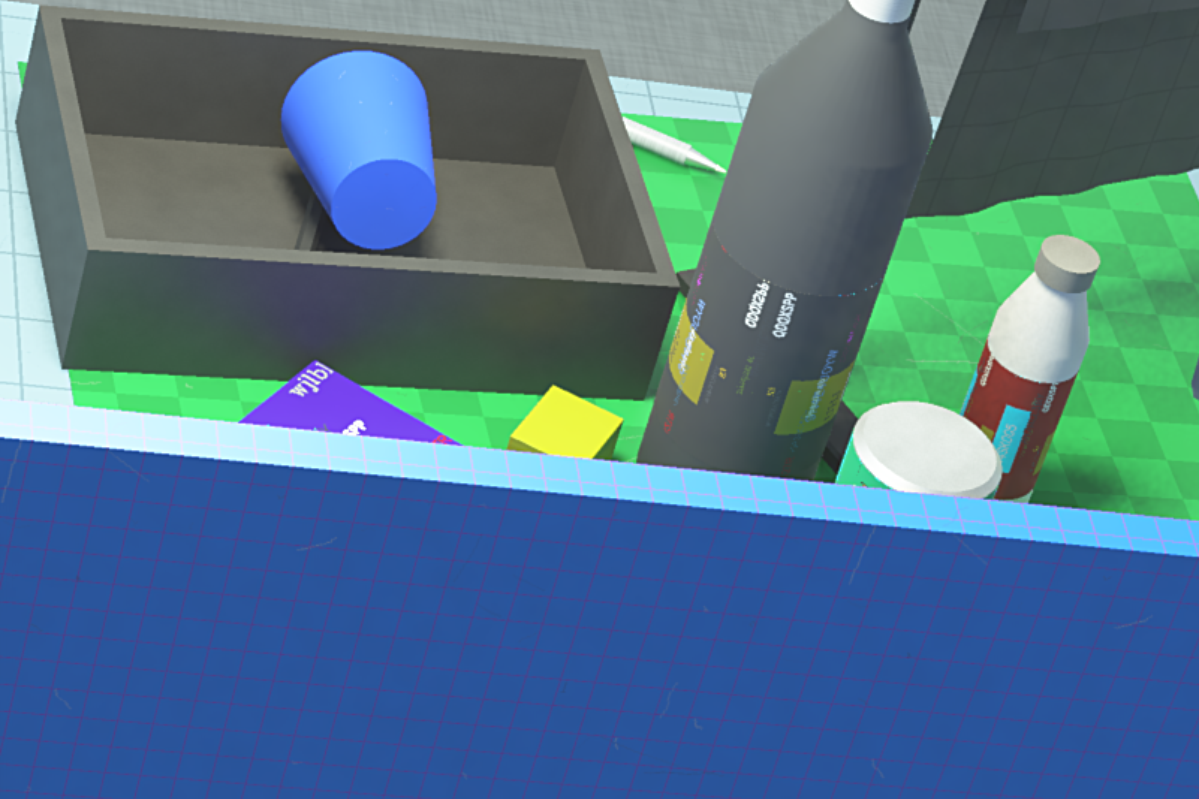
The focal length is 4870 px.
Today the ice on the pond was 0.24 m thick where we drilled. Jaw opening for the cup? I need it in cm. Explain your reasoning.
Distance from the camera ~ 247.1 cm
Opposite edges: (295, 157), (430, 144)
Span in the image = sqrt((430 - 295)**2 + (157 - 144)**2) = 136 px
Actual span = distance from the camera * span in the image / focal length = 247.1 * 136 / 4870 = 6.9 cm
